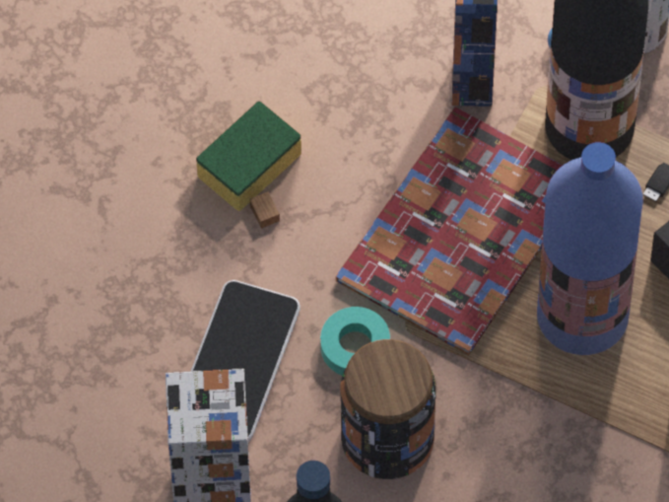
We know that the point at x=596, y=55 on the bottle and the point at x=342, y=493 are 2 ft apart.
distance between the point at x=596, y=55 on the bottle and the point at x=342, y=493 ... 2 ft
